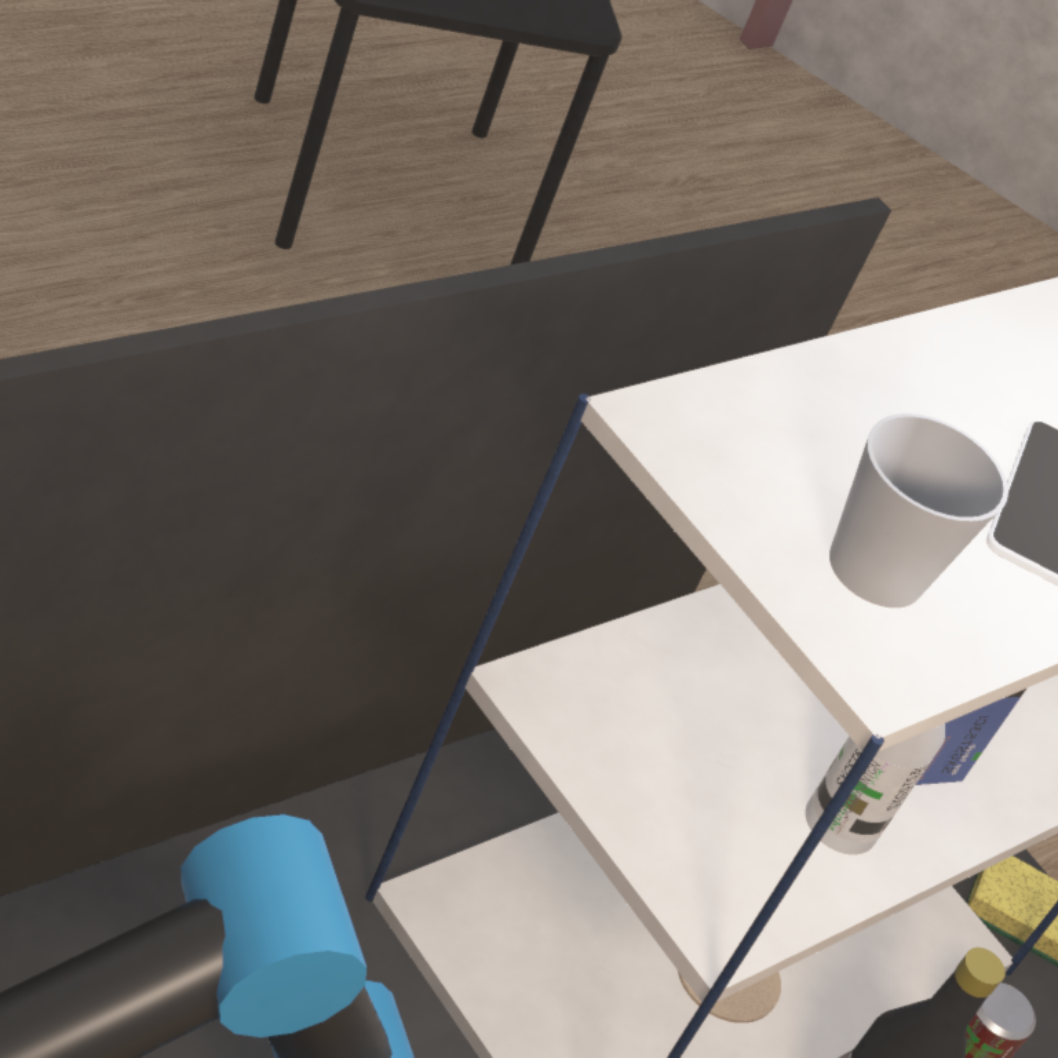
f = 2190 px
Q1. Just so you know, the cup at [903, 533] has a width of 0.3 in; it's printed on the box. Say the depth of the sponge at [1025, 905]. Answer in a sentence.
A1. That's 6.4 feet.

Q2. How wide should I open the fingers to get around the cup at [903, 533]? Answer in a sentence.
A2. I think there's been a mix-up: it looks like 0.3 feet, not 0.3 in.

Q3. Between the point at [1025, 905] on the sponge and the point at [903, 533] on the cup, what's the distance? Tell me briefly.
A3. 2.5 feet

